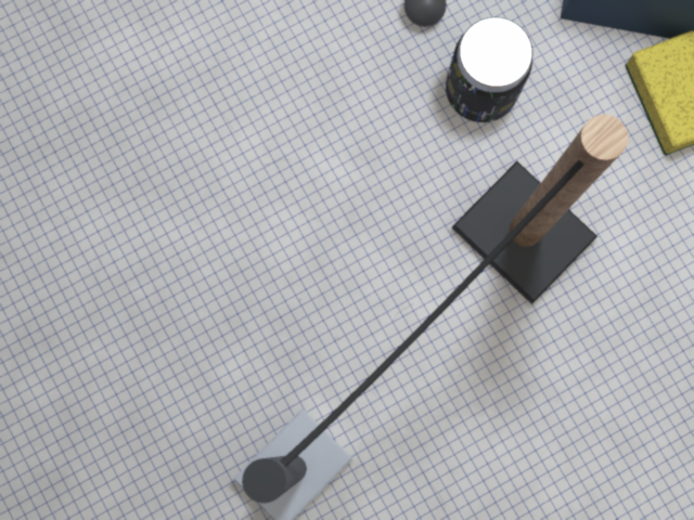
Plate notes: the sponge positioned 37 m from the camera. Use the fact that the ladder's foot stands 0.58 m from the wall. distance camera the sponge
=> I think there's been a mix-up: it looks like 1.041 m, not 37 m.
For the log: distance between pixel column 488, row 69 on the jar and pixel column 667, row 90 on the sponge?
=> 0.184 m.
